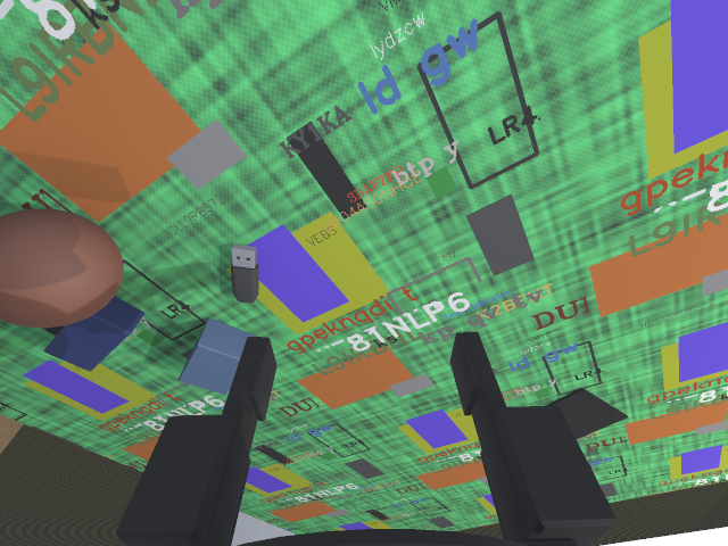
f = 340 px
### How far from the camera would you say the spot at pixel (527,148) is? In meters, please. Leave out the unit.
0.154

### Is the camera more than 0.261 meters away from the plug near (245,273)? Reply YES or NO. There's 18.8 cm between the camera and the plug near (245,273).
NO

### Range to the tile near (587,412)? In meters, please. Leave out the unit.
0.295

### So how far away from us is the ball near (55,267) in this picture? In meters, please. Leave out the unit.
0.139

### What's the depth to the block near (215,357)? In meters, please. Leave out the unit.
0.209

